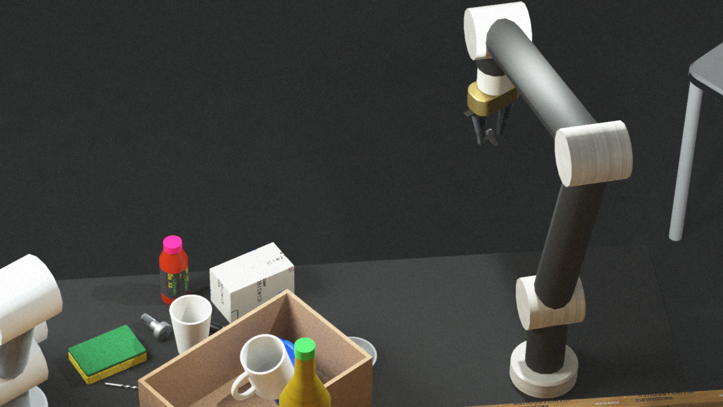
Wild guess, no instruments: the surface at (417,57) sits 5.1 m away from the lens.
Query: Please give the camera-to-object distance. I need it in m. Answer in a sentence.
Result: The distance from the camera to the surface at (417,57) is 5.56 m.
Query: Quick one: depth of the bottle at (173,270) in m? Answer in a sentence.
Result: The distance from the camera to the bottle at (173,270) is 3.84 m.
